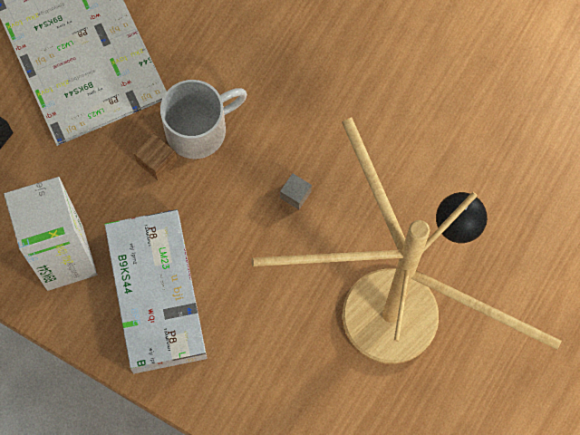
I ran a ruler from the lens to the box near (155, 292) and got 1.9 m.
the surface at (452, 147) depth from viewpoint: 2 m
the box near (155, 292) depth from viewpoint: 1.9 m
